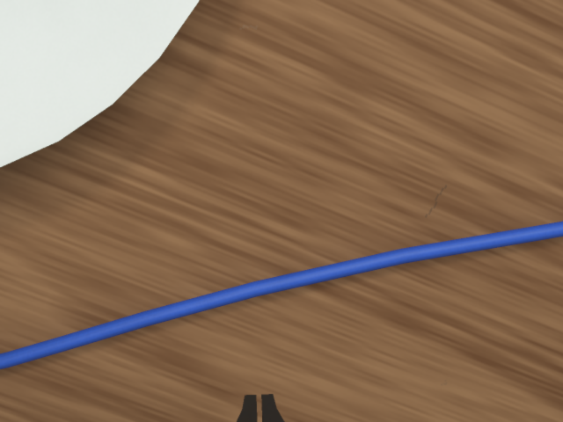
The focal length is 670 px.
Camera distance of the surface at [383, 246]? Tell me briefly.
It's about 21.5 cm away.

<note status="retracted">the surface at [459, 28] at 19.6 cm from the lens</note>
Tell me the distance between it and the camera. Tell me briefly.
20.5 cm.

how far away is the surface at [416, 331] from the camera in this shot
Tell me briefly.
22.1 cm from the camera.

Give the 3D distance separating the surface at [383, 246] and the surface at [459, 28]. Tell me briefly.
7 cm

